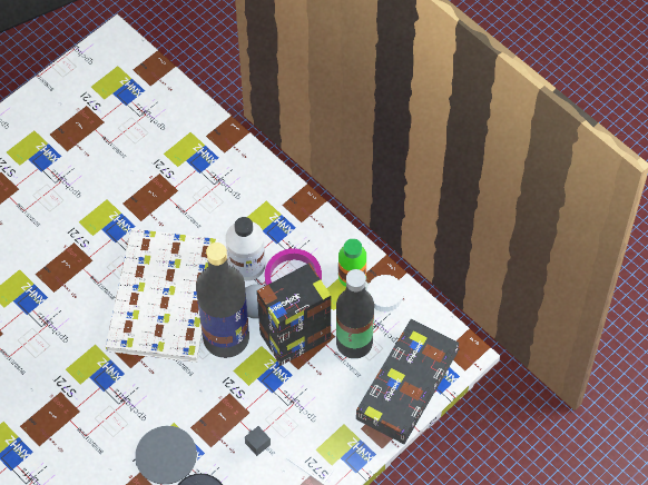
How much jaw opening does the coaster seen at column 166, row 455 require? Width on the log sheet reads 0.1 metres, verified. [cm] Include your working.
Physical span = 10.0 cm (as stated)
There's nothing to calculate: the width is 10.0 cm.
